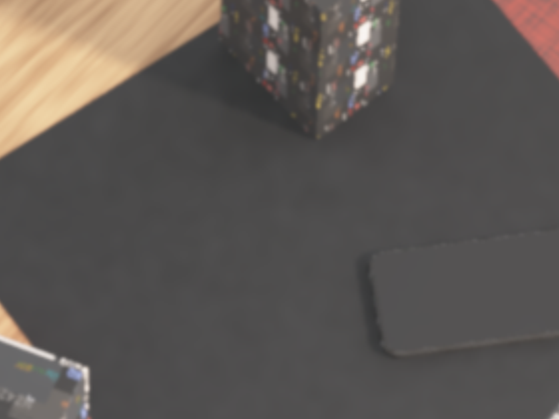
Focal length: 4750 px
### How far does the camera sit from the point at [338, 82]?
Around 2.85 meters

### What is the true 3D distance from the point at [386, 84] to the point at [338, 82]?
Around 0.07 meters

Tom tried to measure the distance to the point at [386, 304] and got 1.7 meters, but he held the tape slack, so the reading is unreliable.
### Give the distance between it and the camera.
Around 2.84 meters

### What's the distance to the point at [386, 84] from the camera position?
Around 2.91 meters

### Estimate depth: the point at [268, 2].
Around 2.82 meters

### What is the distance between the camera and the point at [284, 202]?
Around 2.88 meters

